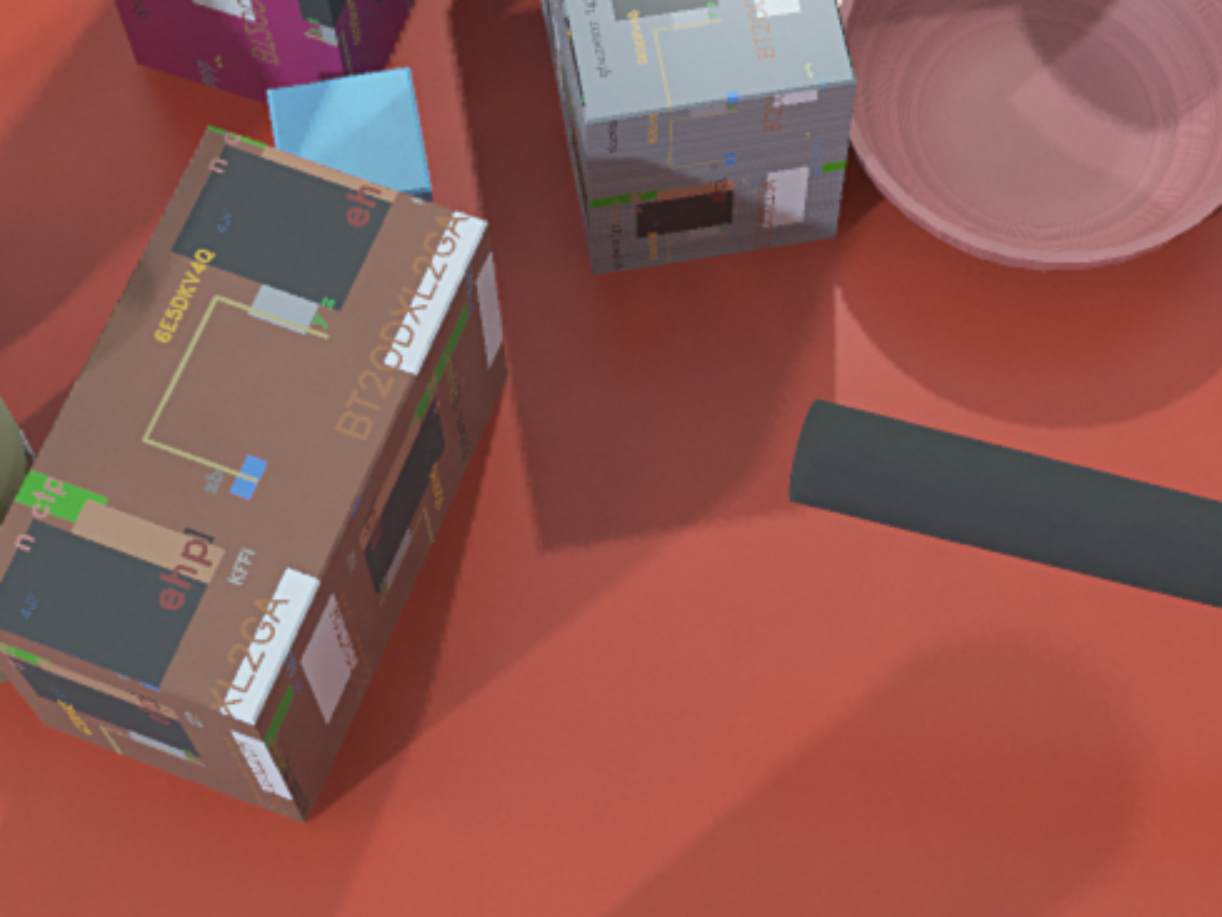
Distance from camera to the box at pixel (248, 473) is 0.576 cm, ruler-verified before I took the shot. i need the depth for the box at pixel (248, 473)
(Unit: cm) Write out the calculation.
0.576 cm can't be right, so I'll go by the picture.
True size: about 14.7 cm
Edge pixels: (116, 751), (372, 184)
Size in pixels = sqrt((372 - 116)^2 + (751 - 184)^2) = 622 px
Focal length: about 2480 px
Distance from the camera = focal length * true size / size in pixels = 2480 * 14.7 / 622 = 58.6 cm
